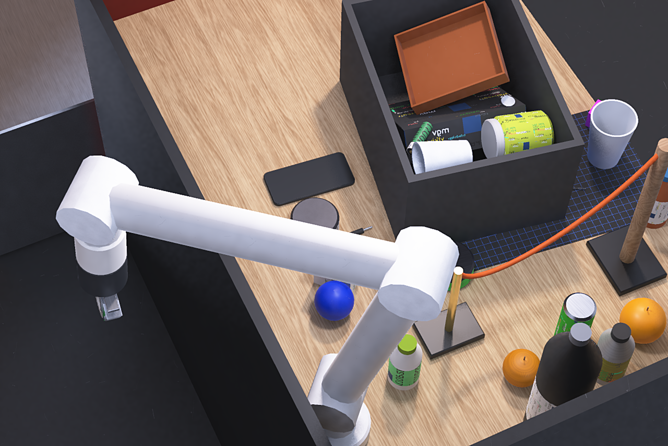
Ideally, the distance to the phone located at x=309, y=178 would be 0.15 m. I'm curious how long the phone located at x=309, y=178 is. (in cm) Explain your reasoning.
Distance from the camera ≈ 253.2 cm
Endpoints: (268, 190), (349, 167)
Apparent size = √((349 - 268)² + (190 - 167)²) = 84 px
Focal length ≈ 1420 px
Physical size = distance from the camera × apparent size / focal length = 253.2 × 84 / 1420 = 15.0 cm
